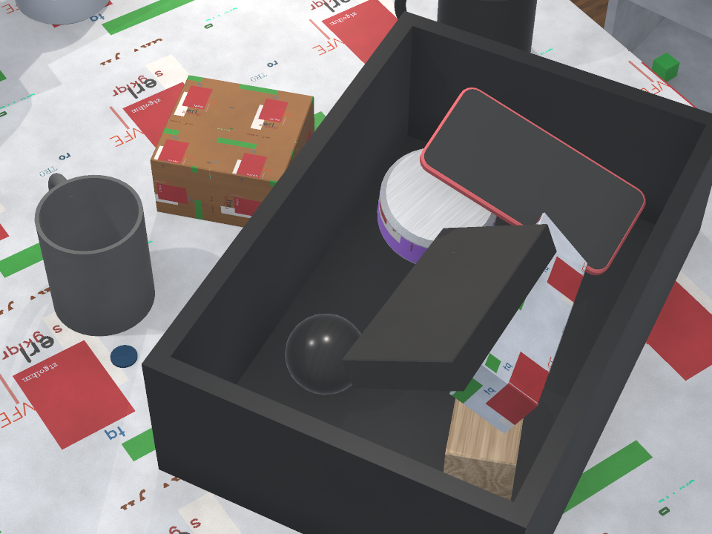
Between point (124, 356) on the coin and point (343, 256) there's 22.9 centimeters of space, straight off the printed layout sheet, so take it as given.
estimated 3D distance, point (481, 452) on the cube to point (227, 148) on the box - 40 centimeters
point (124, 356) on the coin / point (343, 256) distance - 22.9 centimeters
